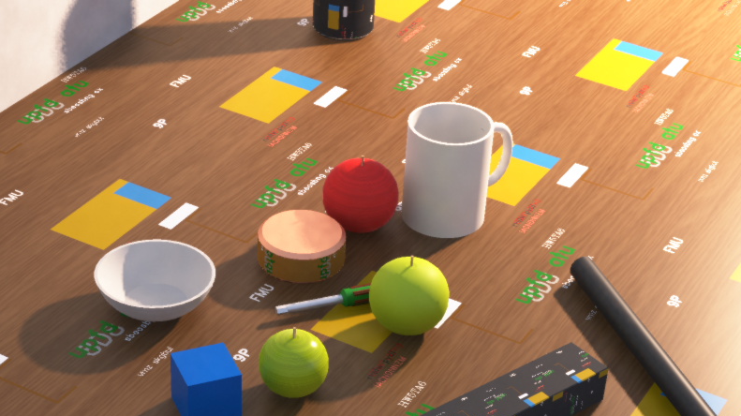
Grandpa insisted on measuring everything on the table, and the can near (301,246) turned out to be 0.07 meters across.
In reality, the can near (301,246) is 0.07 meters wide.
